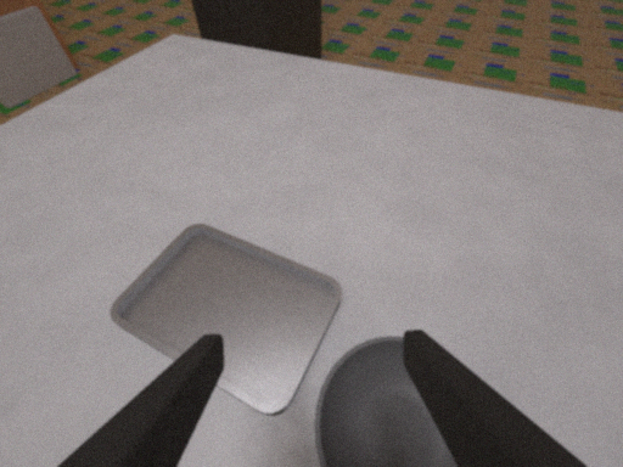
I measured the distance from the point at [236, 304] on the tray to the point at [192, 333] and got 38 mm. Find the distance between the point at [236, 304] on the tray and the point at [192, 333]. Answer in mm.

38 mm

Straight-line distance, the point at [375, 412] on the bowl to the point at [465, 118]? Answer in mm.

379 mm

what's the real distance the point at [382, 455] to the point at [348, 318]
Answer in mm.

89 mm

